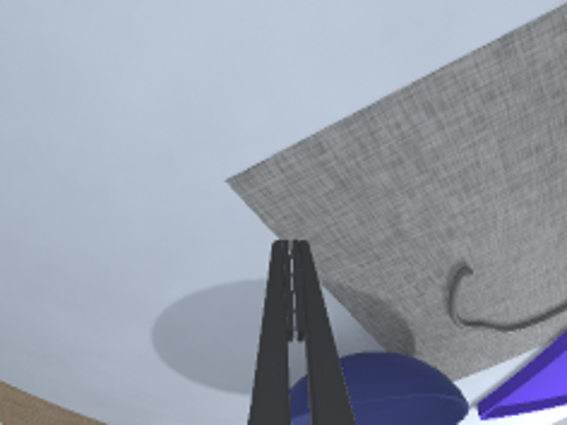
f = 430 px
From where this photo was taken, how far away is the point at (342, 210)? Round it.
around 22 cm
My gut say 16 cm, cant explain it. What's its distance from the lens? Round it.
around 22 cm
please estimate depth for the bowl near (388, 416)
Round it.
around 37 cm
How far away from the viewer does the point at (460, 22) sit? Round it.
around 15 cm
